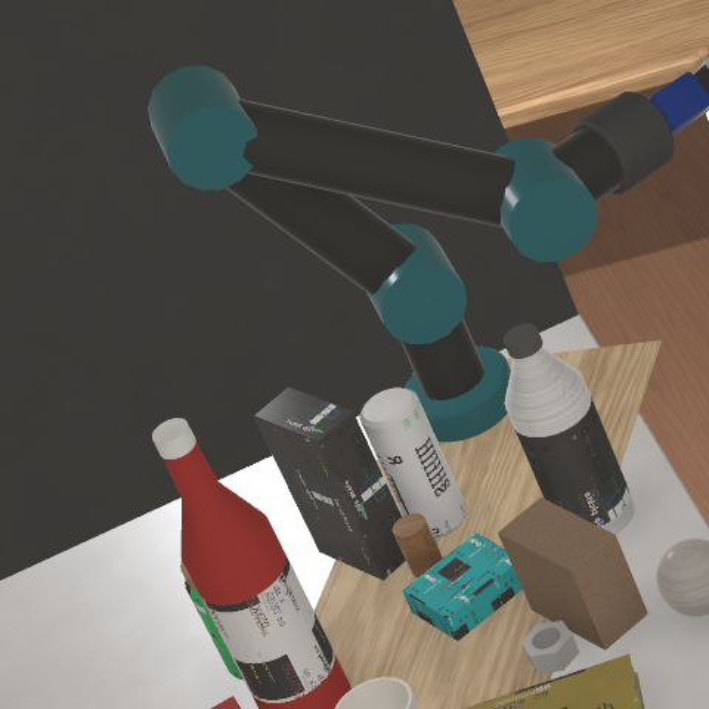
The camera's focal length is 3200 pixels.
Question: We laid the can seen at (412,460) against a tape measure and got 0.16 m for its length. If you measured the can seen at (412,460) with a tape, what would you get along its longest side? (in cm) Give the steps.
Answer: Real size = 16.0 cm (given)
There's nothing to calculate: the length is 16.0 cm.
